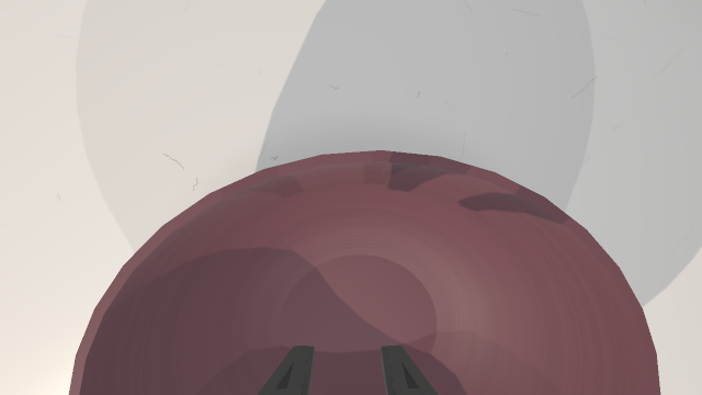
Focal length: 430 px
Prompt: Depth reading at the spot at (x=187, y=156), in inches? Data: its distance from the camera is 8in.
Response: 8in

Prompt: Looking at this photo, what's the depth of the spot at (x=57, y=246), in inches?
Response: 8.3in

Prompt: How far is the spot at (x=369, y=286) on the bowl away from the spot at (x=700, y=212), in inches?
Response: 6.8in

